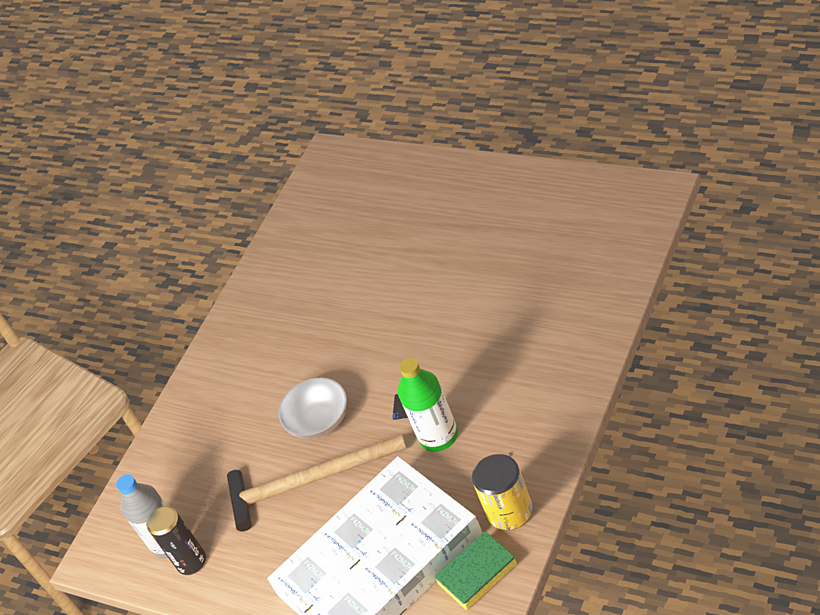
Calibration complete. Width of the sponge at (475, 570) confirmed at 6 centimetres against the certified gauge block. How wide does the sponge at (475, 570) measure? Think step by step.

Physical size ≈ 6.0 cm (as stated)
There's nothing to calculate: the width is 6.0 cm.
